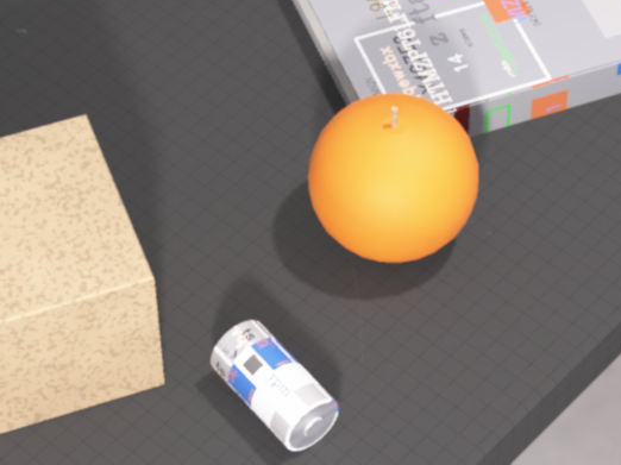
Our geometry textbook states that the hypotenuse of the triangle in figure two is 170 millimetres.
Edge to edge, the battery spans 25 millimetres.
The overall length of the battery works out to 55 millimetres.
